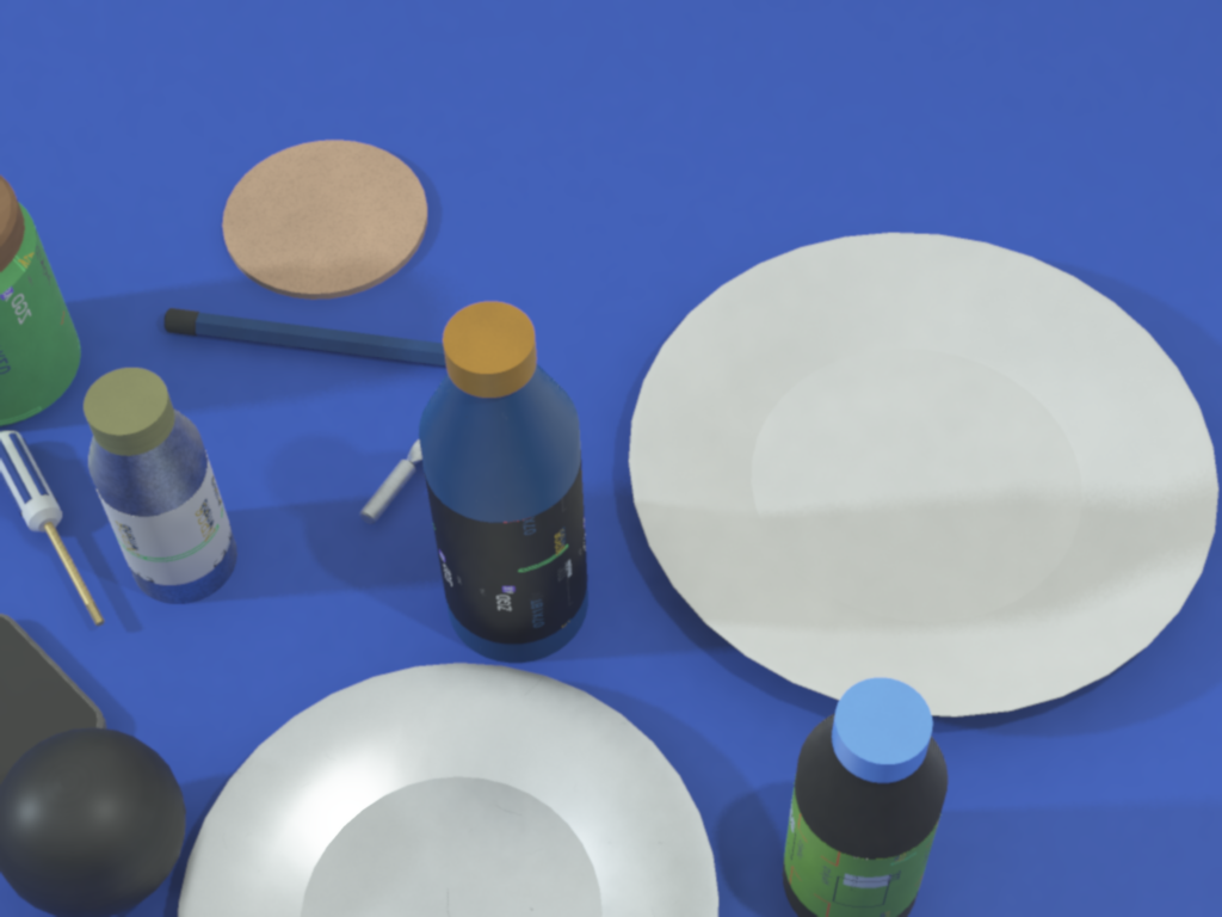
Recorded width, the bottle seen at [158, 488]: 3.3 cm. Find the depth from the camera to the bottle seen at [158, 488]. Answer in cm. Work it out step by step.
Physical size ≈ 3.3 cm, as given
Edges: (103, 503), (210, 467)
Apparent size = √((210 − 103)² + (503 − 467)²) = 113 px
Focal length ≈ 1960 px
Depth = focal length × physical size / apparent size = 1960 × 3.3 / 113 = 57.2 cm
